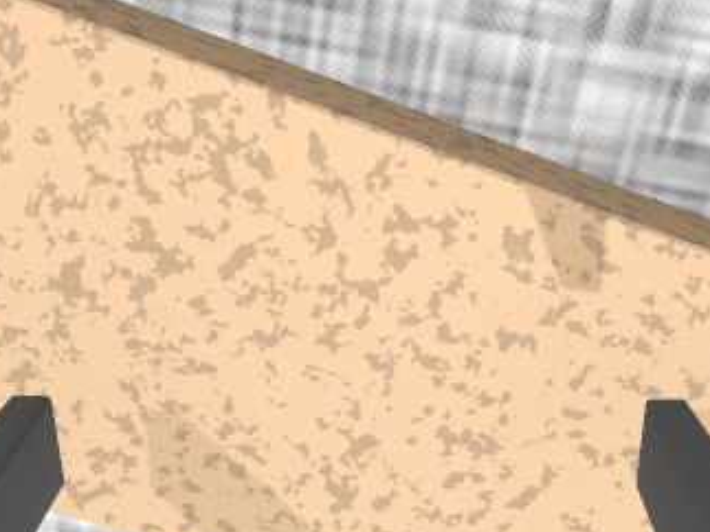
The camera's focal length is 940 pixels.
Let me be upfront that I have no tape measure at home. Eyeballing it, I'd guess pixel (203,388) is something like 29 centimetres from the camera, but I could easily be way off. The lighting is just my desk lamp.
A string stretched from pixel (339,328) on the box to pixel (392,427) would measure 2.5 centimetres.
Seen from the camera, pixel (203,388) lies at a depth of 20 centimetres.
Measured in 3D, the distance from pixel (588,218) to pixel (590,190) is 1.4 centimetres.
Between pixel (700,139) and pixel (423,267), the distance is 6.8 centimetres.
